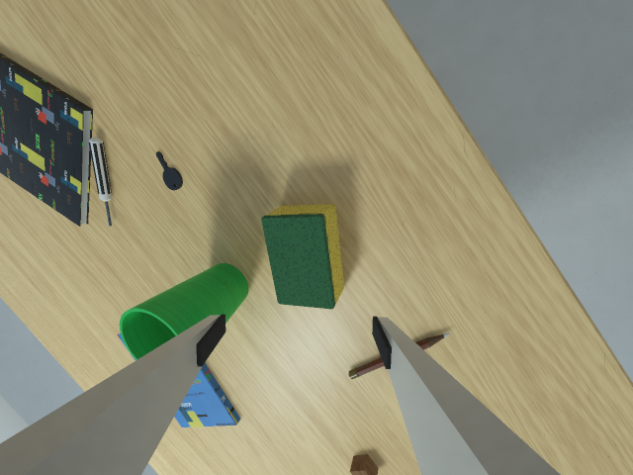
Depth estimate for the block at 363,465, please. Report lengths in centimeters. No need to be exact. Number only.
38

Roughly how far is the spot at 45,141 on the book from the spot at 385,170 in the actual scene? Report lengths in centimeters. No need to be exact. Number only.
42

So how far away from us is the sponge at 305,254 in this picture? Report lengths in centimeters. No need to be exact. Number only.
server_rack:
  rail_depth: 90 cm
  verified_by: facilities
26

